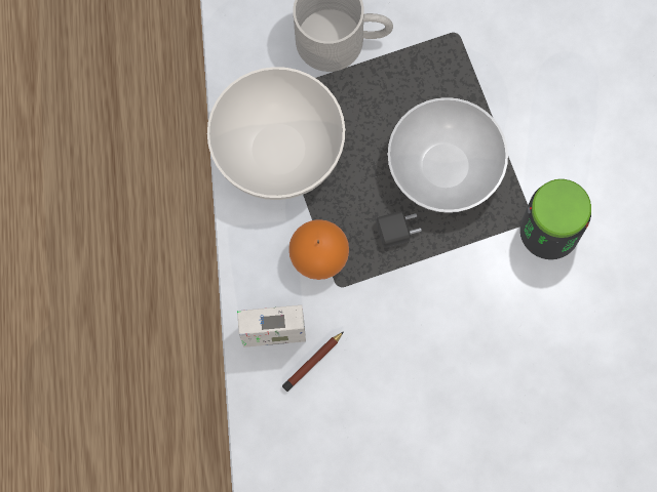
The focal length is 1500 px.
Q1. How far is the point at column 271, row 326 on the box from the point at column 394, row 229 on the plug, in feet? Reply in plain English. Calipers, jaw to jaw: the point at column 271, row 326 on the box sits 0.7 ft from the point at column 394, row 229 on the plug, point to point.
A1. As the crow flies, the point at column 271, row 326 on the box to the point at column 394, row 229 on the plug is 0.7 ft.

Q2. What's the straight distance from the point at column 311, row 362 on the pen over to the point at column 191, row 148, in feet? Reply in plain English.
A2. As the crow flies, the point at column 311, row 362 on the pen to the point at column 191, row 148 is 3.3 ft.

